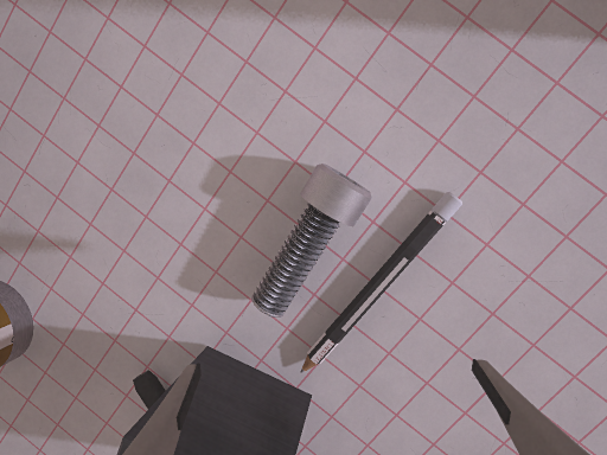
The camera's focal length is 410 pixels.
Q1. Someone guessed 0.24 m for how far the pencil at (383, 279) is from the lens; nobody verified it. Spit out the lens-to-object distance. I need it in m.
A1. 0.209

